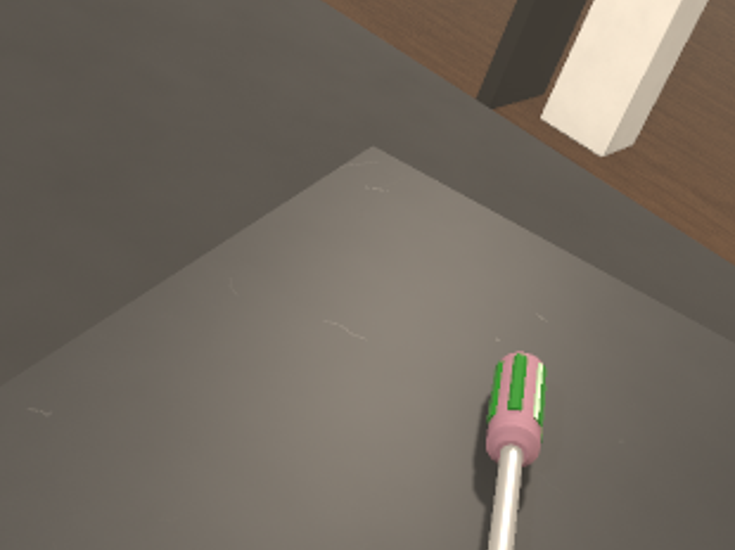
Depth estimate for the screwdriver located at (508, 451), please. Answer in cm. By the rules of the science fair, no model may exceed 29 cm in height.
About 29.5 cm
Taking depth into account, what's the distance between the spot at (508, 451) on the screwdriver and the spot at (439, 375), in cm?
About 4.3 cm
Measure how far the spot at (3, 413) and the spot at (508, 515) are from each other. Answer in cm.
About 12.9 cm
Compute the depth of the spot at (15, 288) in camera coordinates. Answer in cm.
About 30.1 cm
